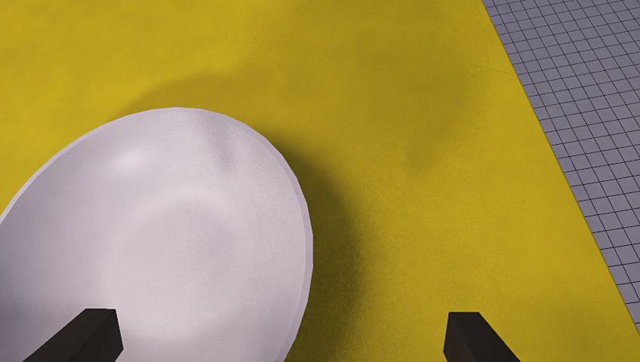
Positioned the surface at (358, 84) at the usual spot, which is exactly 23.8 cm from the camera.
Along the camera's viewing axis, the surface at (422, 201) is 20 cm out.
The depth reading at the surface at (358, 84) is 23.8 cm.
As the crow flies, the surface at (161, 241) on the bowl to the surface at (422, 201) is 15.6 cm.
